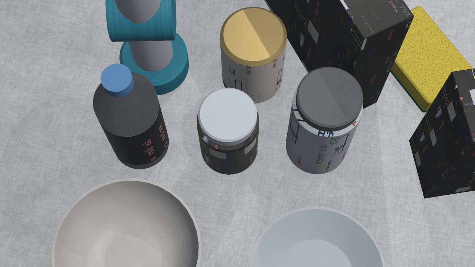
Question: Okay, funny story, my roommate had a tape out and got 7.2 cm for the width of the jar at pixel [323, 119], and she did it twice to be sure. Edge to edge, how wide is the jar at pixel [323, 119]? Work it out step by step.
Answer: True size = 7.2 cm (your figure)
There's nothing to calculate: the width is 7.2 cm.
